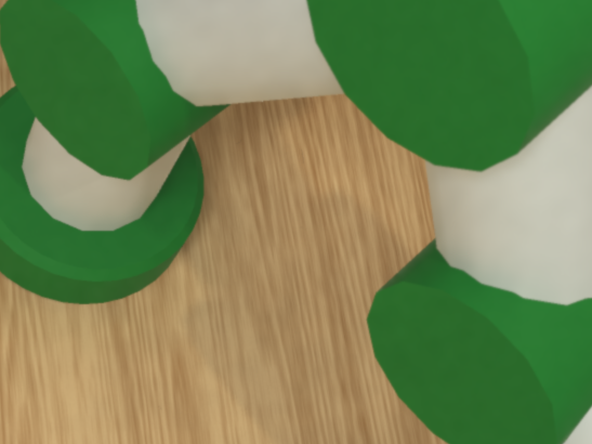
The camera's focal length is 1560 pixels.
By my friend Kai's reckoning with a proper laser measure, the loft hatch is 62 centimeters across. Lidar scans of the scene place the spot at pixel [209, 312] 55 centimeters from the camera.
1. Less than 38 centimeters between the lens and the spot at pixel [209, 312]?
no
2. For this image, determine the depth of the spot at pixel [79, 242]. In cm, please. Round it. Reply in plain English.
In camera coordinates, the spot at pixel [79, 242] has a depth of 52 centimeters.
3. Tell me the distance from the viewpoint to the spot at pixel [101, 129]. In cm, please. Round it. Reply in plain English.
The camera sees the spot at pixel [101, 129] at a depth of 44 centimeters.
